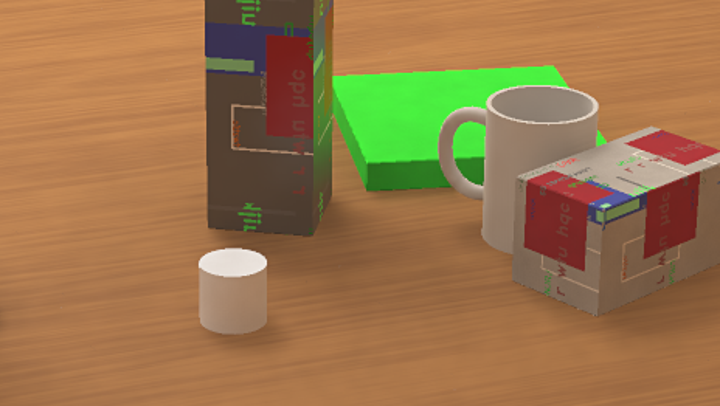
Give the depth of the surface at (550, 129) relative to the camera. Around 155 cm.
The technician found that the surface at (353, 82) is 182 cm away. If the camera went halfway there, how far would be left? 91 cm.
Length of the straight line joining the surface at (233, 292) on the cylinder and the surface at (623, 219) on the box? Around 24 cm.
